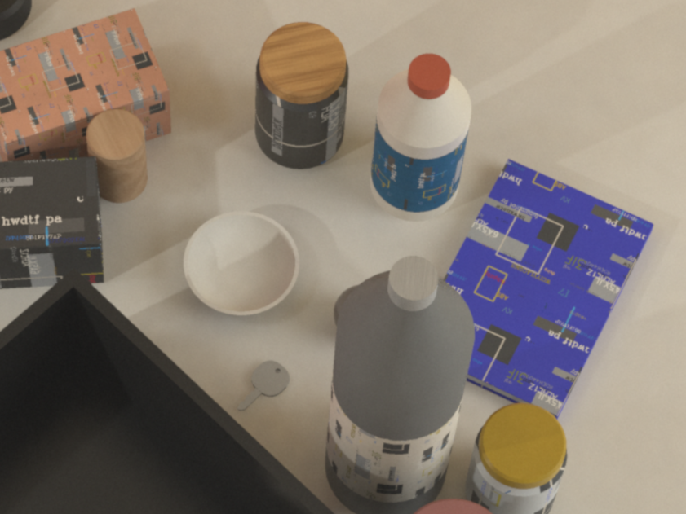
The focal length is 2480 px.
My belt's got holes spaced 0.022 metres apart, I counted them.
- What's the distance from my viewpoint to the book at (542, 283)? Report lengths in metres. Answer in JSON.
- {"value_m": 1.84}
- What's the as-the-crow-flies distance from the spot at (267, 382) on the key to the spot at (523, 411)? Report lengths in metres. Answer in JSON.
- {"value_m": 0.21}
